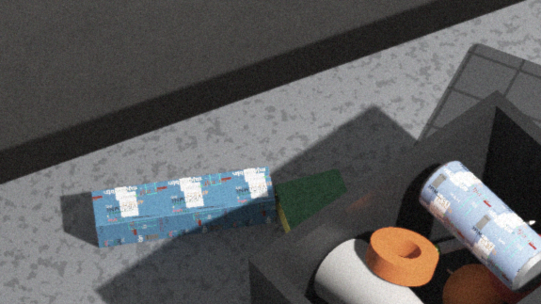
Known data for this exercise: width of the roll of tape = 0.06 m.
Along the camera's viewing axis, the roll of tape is 1.53 m out.
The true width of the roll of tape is 0.06 m.
